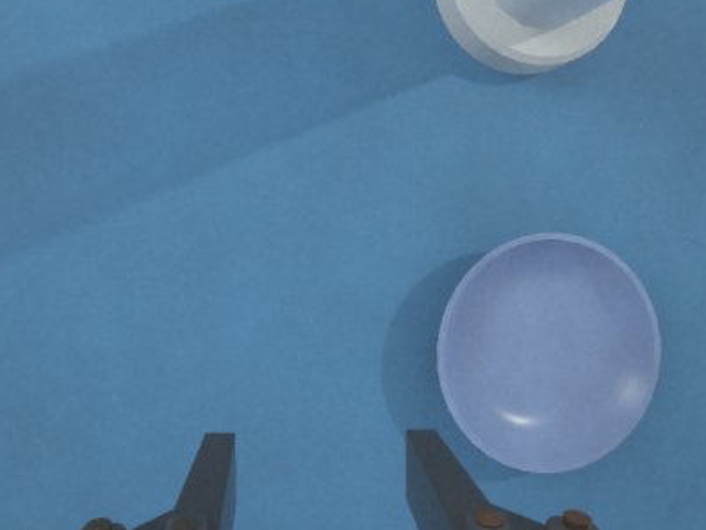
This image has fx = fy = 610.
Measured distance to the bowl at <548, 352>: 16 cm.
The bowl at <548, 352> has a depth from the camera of 16 cm.
